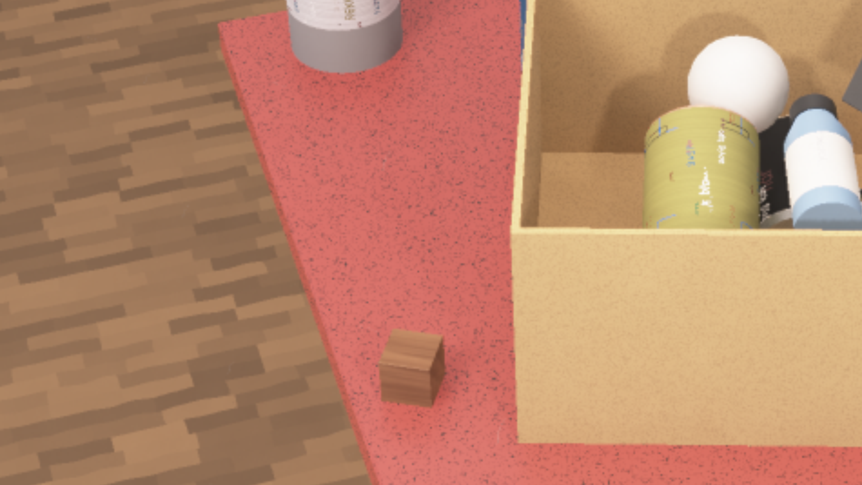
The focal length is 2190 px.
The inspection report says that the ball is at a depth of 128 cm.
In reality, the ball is 6 cm wide.
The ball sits 128 cm from the camera.
